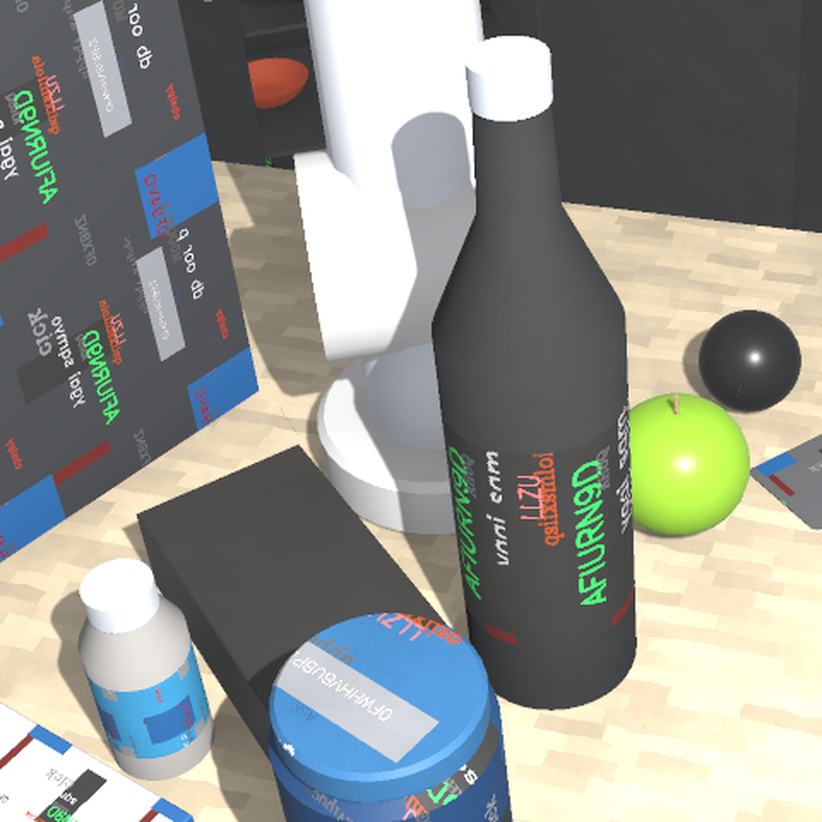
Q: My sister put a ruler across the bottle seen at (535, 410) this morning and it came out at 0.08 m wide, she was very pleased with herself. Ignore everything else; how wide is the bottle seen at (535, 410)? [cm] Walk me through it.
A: True size = 8.0 cm (as stated)
So the width is 8.0 cm.
